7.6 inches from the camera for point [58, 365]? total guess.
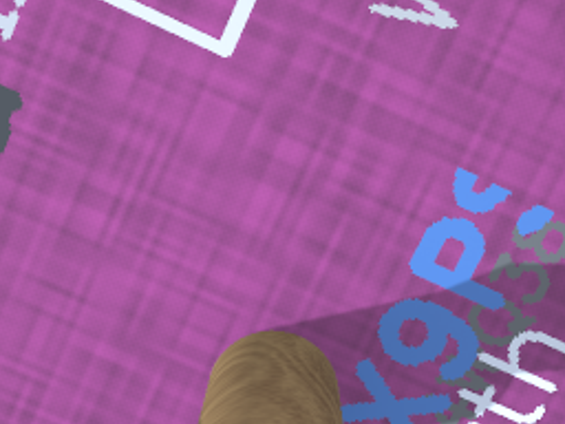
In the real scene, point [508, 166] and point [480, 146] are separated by 0.3 inches, point to point.
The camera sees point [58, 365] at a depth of 6.2 inches.
